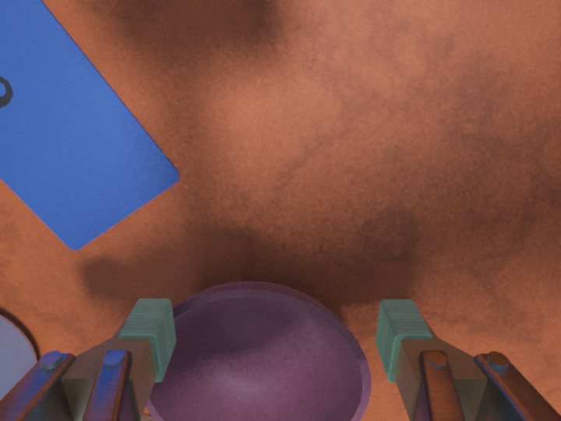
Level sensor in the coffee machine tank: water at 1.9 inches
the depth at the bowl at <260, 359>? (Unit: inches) approx. 6.1 inches
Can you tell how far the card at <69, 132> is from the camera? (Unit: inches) approx. 4.9 inches
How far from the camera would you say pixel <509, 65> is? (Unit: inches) approx. 4.4 inches
